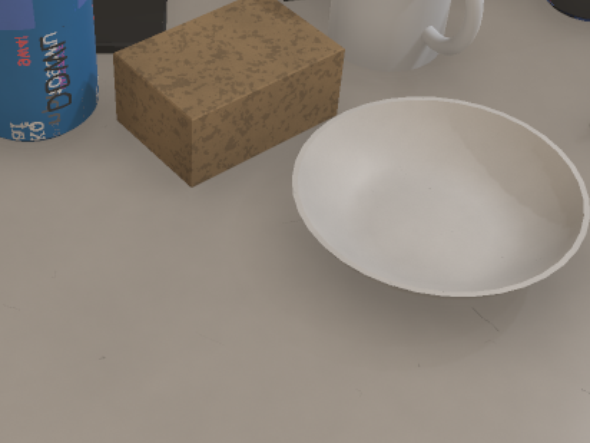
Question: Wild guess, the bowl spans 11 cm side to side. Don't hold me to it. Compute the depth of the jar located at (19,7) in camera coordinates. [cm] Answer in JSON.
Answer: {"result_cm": 57.7}

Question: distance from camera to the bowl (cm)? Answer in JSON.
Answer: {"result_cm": 61.6}

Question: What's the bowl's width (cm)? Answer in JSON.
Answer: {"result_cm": 15}

